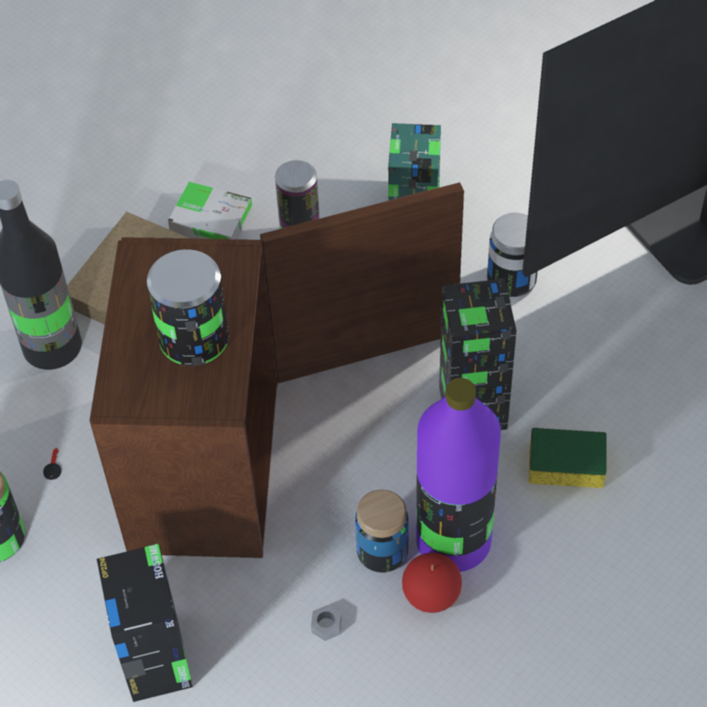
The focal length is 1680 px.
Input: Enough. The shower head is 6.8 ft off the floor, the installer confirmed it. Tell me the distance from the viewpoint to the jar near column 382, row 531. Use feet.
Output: 6.1
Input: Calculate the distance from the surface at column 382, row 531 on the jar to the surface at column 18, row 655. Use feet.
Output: 1.4
